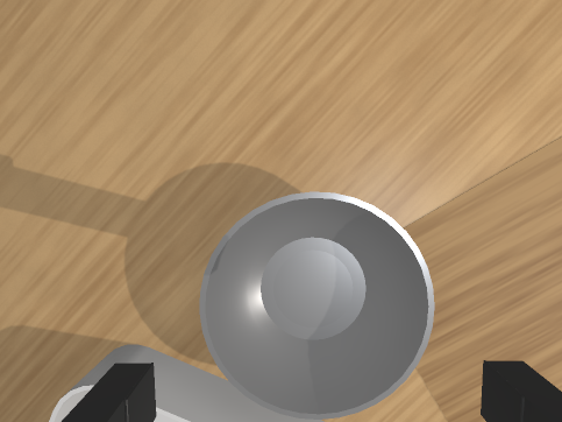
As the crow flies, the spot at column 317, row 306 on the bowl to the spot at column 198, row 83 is 14.6 cm.
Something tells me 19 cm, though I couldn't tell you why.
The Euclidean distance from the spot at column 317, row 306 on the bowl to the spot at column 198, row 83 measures 14.6 cm.
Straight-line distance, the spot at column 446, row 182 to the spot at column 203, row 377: 18.5 cm.
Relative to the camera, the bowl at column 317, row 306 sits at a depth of 21.7 cm.
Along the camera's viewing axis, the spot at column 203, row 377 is 22.1 cm out.
